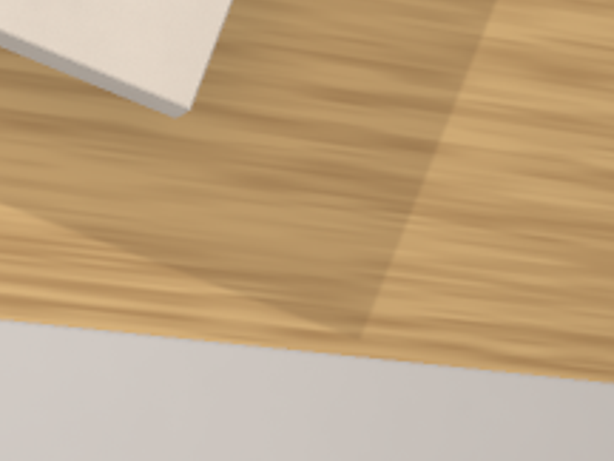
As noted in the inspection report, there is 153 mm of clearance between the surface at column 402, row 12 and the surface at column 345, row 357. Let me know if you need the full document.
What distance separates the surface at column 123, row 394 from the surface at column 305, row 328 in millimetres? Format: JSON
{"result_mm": 86}
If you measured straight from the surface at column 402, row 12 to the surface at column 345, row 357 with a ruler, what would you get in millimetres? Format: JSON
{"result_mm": 153}
